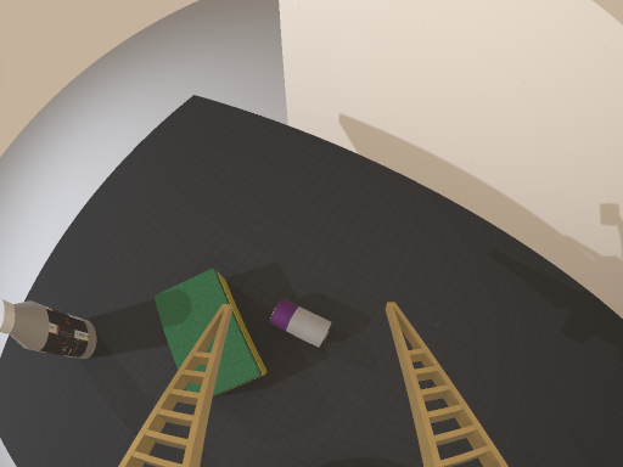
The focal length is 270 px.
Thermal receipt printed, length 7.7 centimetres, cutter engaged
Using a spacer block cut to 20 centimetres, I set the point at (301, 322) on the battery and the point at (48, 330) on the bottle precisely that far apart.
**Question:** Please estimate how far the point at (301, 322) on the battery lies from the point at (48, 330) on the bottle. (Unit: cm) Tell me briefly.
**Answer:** I'll go with the given 20 centimeters.

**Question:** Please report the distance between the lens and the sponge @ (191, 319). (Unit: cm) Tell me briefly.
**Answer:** The depth is 17.2 centimeters.

